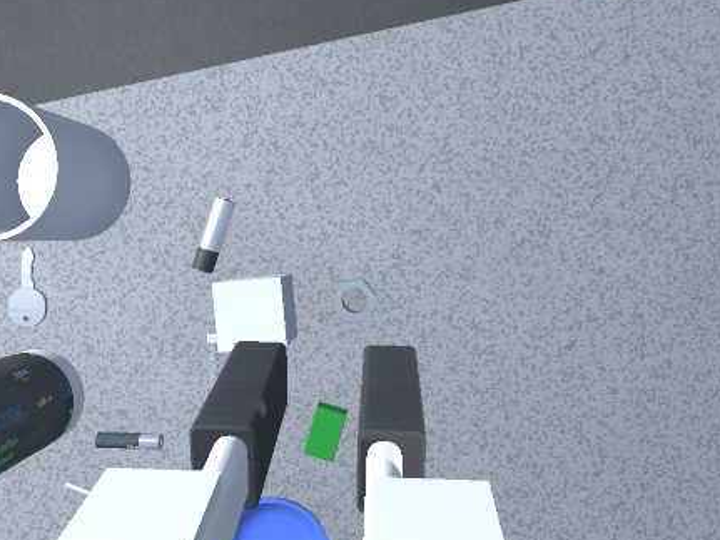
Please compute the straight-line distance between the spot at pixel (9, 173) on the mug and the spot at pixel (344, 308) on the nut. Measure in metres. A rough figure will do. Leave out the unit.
0.24

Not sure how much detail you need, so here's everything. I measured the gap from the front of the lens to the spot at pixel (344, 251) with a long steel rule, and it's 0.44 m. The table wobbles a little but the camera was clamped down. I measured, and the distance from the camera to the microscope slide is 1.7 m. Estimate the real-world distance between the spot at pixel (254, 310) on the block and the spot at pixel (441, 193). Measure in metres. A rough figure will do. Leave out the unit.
0.15

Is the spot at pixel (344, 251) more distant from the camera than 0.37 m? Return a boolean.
True

